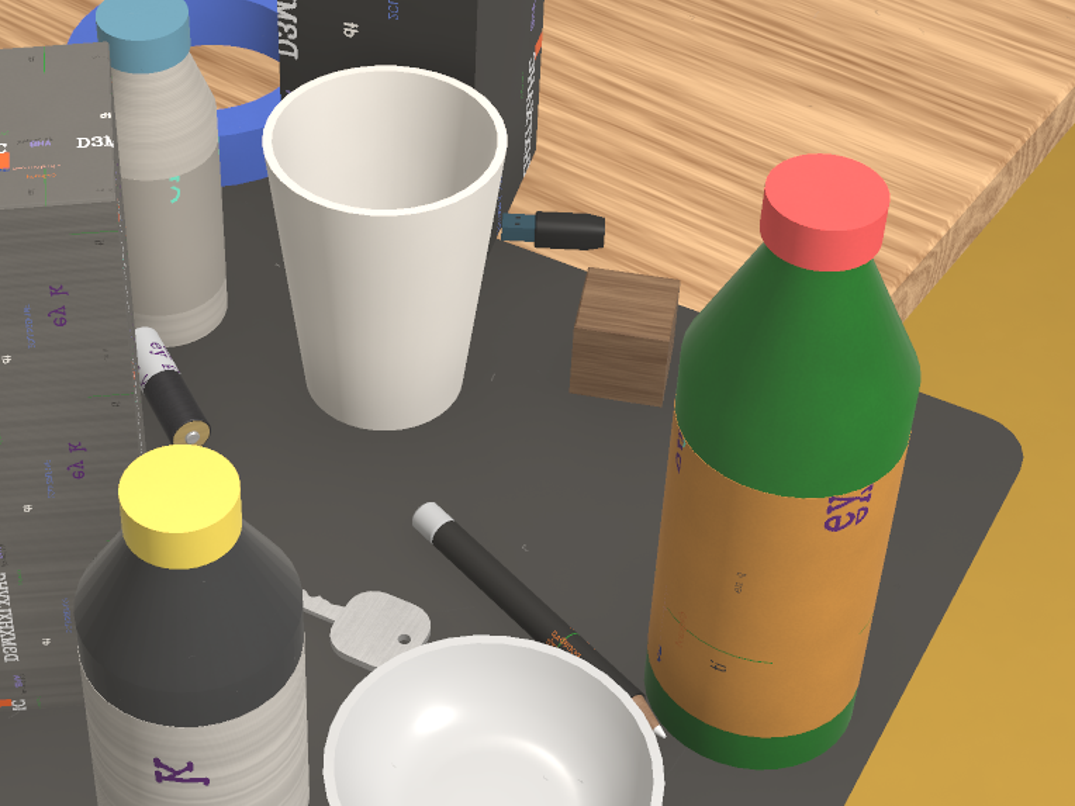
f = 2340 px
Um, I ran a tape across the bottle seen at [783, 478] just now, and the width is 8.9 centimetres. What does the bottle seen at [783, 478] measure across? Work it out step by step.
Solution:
Real span: about 8.9 cm (your figure)
There's nothing to calculate: the width is 8.9 cm.
